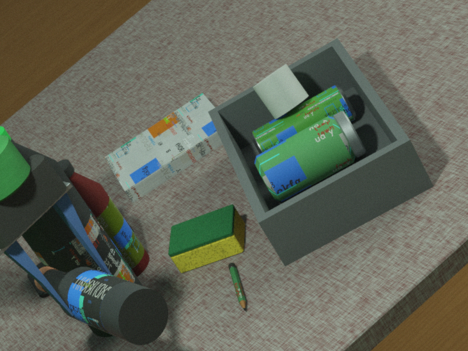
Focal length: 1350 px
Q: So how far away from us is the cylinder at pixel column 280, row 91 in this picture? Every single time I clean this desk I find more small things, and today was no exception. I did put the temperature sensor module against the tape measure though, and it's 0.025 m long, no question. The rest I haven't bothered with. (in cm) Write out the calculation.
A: Actual size ≈ 5.3 cm
Opposite edges: (264, 103), (297, 80)
Size in pixels = sqrt((297 - 264)^2 + (103 - 80)^2) = 40 px
Depth = focal length * actual size / size in pixels = 1350 * 5.3 / 40 = 178.9 cm
